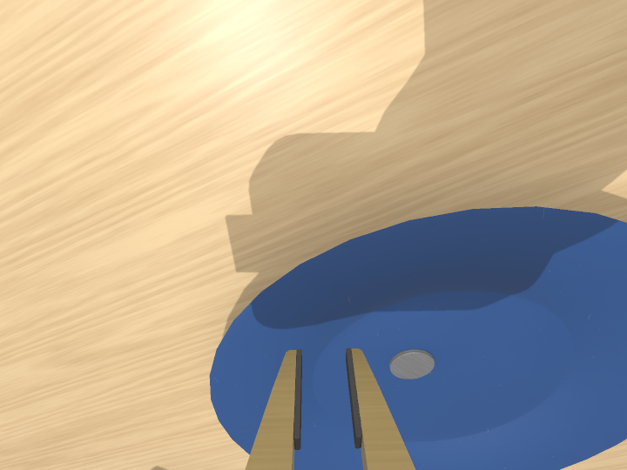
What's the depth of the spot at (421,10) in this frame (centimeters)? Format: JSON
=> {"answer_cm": 9.4}
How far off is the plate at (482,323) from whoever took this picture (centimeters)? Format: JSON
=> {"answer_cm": 15.8}
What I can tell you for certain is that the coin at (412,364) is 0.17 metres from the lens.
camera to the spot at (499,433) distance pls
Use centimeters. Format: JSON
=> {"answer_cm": 20.9}
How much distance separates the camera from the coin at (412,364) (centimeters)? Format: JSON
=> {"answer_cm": 17}
